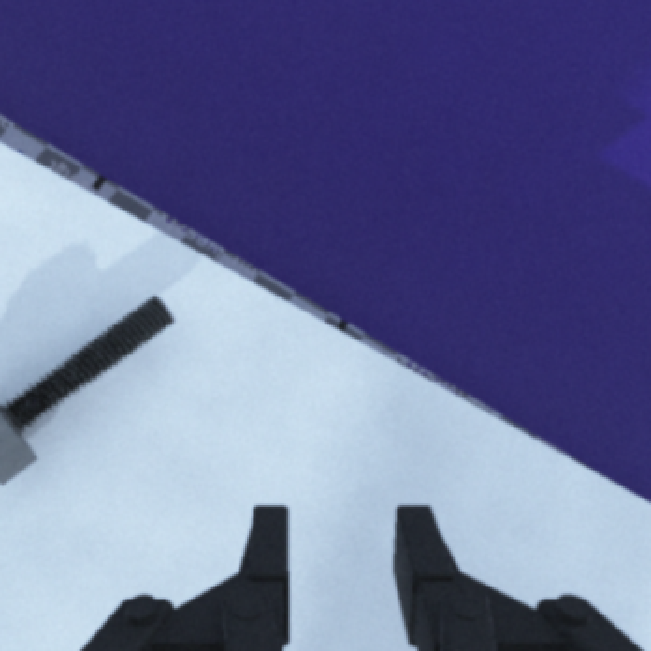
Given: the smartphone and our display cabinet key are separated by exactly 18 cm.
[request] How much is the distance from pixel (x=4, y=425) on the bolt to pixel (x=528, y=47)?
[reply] Around 39.4 cm, point to point.
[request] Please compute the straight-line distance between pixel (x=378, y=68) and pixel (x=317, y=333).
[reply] About 35.4 cm apart.
